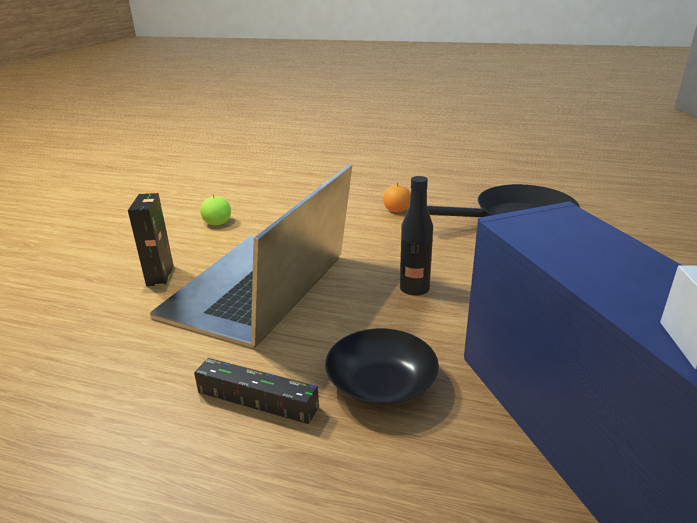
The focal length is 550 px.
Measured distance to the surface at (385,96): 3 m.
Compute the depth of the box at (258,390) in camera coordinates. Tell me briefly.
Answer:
The depth of the box at (258,390) is 0.943 m.
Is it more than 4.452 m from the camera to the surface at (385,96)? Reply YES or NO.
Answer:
NO
